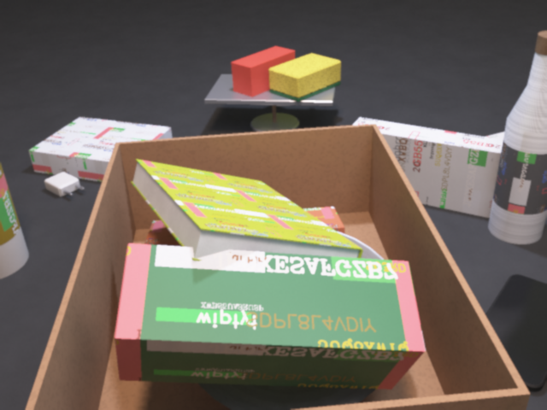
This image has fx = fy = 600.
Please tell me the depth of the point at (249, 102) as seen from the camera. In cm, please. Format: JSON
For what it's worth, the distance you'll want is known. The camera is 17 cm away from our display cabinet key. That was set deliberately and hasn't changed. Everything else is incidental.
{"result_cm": 91.5}
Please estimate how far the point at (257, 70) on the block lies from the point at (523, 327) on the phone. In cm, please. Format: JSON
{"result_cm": 54.1}
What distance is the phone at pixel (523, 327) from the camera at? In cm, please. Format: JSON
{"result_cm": 55.8}
